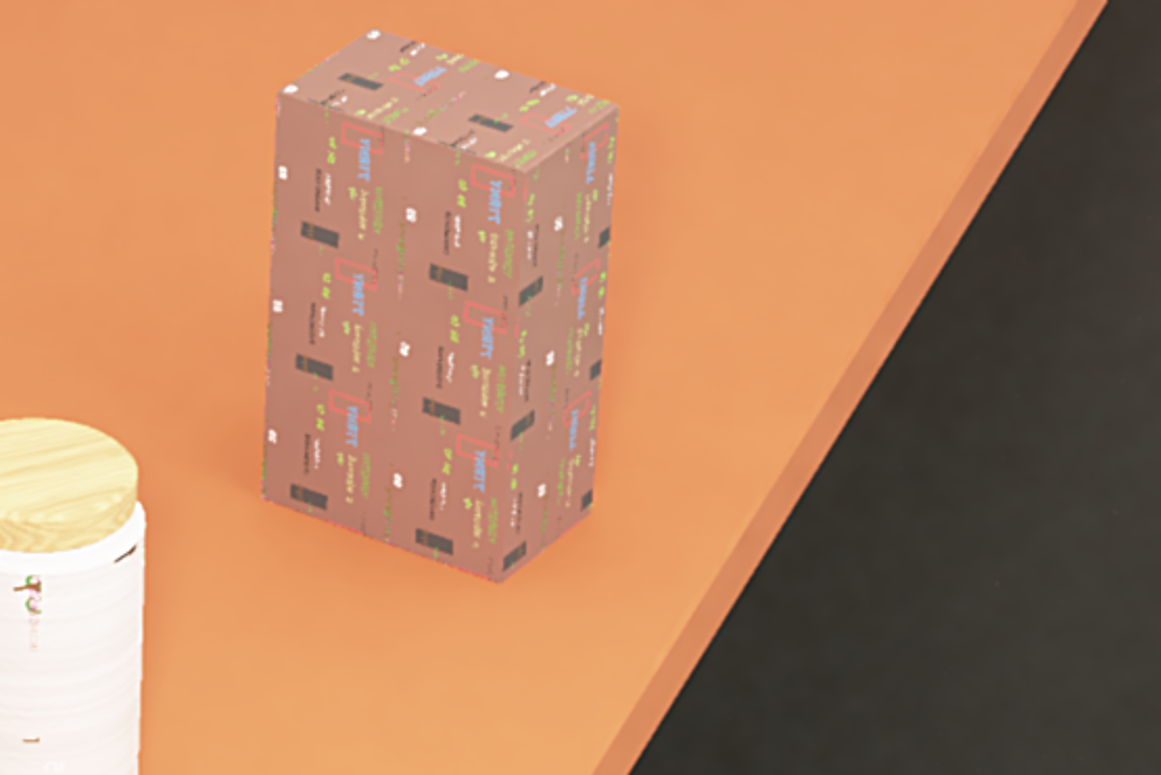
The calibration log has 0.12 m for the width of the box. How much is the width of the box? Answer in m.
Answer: 0.12 m
